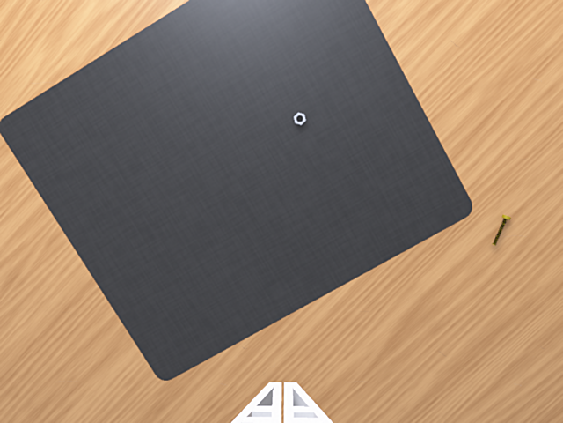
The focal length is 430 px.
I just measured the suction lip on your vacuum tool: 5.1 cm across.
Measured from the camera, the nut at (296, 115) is 38.7 cm away.
